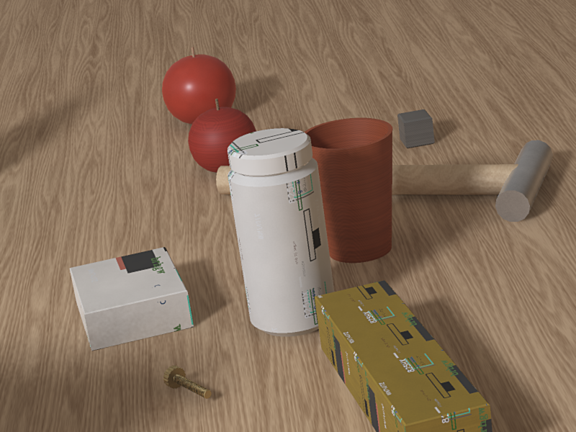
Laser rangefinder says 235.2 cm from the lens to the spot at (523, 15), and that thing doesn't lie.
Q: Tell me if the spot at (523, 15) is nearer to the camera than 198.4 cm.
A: No.
